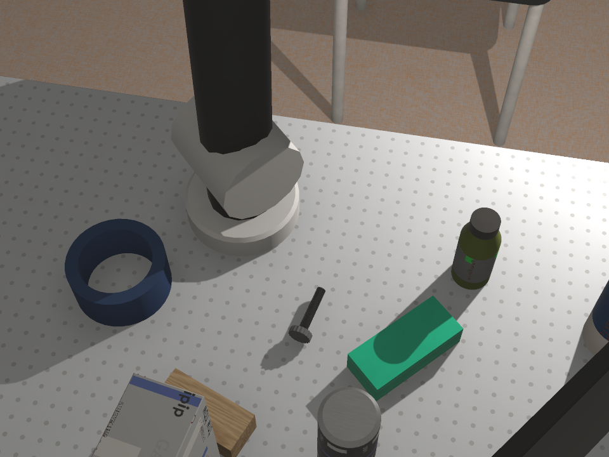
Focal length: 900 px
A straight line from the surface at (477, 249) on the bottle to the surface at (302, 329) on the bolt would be 7.6 inches long.
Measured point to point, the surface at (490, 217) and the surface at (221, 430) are 13.1 inches apart.
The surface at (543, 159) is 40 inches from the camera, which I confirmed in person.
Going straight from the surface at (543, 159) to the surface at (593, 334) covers 9.2 inches.
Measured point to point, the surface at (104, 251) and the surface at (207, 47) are 11.7 inches apart.
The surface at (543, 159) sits 40 inches from the camera.
